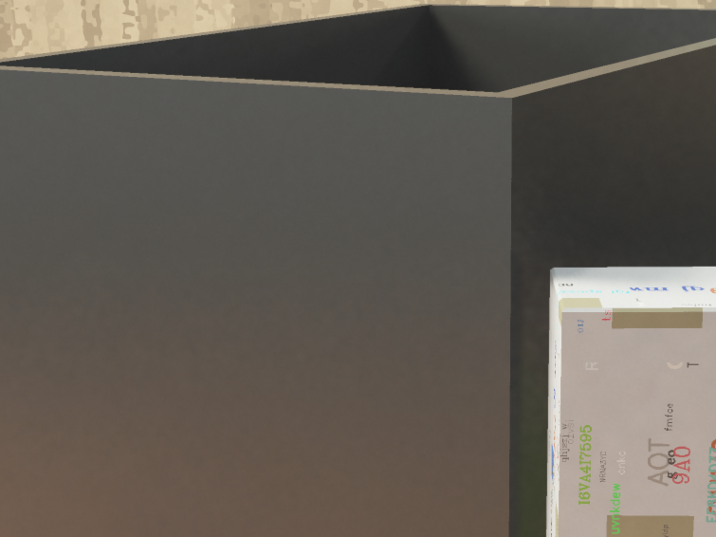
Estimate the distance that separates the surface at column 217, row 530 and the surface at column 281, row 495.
Around 3 cm
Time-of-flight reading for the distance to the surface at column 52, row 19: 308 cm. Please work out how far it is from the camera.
308 cm
